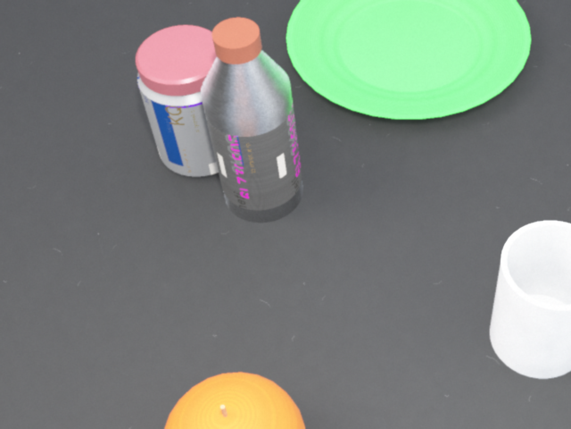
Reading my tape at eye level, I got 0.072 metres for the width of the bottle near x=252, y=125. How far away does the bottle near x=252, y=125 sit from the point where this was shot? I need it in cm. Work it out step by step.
Physical size ≈ 7.2 cm (from the question)
Edges: (209, 129), (292, 110)
Apparent size = sqrt((292 - 209)^2 + (129 - 110)^2) = 85 px
Focal length ≈ 890 px
Depth = focal length * physical size / apparent size = 890 * 7.2 / 85 = 75.4 cm
